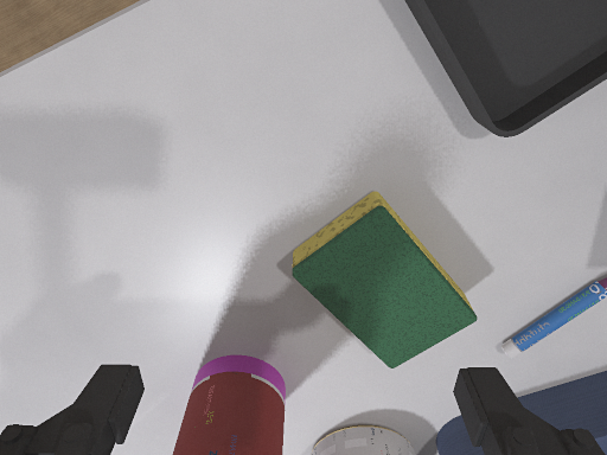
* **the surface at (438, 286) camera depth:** 23.5 cm
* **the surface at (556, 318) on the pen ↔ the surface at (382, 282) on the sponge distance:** 12.3 cm
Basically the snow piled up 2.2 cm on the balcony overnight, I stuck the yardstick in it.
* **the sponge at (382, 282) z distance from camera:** 23.4 cm
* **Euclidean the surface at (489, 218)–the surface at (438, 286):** 5 cm
